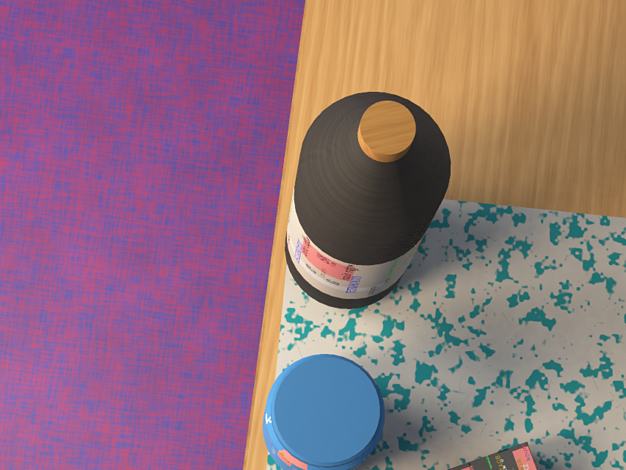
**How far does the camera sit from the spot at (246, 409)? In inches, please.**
About 72.5 inches

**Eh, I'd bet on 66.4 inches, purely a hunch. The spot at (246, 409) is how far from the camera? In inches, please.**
About 72.5 inches

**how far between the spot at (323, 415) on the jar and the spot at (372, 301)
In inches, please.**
About 5.3 inches

